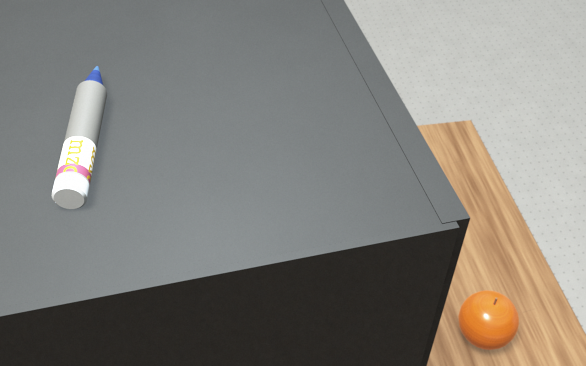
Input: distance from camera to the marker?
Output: 32.3 centimeters
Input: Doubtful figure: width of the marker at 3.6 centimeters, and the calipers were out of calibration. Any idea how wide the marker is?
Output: 1.4 centimeters
